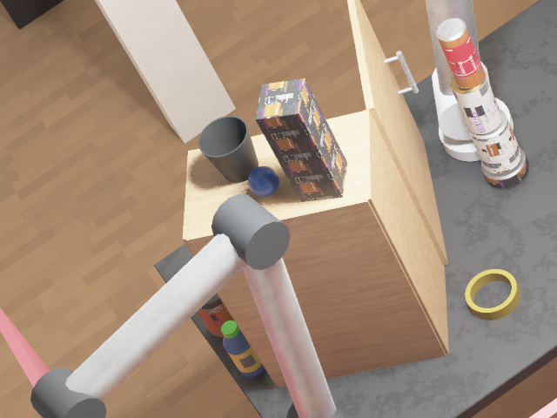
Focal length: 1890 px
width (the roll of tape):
0.09m
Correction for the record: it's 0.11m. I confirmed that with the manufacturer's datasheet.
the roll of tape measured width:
0.11m
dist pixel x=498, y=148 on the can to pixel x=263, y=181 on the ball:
0.69m
